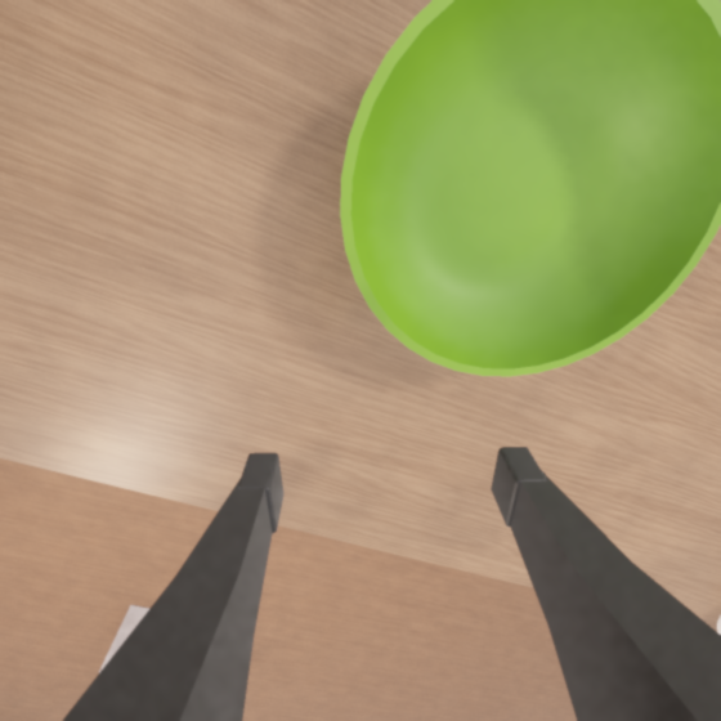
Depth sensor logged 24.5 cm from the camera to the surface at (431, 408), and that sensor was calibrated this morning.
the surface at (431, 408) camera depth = 24.5 cm
